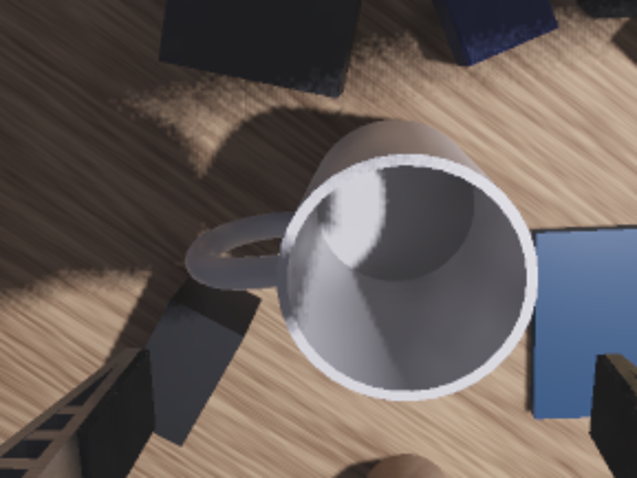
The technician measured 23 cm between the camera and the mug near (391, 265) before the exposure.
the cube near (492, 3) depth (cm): 17.5
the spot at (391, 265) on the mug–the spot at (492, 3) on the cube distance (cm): 10.1
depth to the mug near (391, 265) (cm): 23
